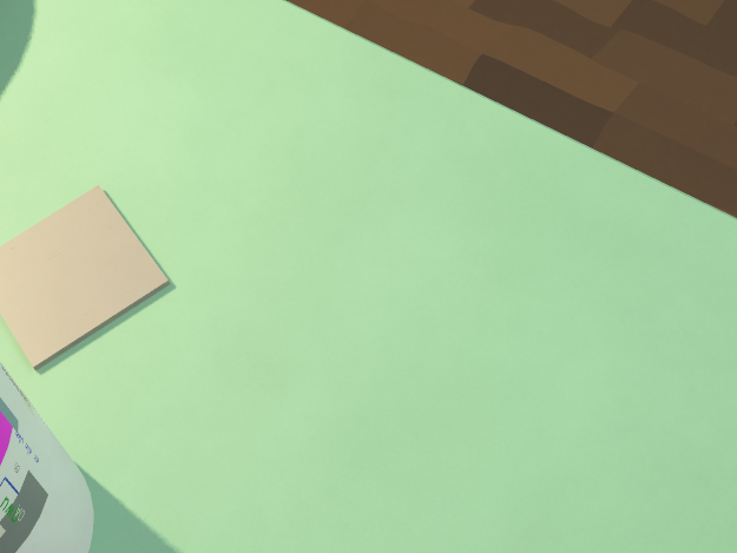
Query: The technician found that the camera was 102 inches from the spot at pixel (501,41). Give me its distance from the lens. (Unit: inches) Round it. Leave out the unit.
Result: 102
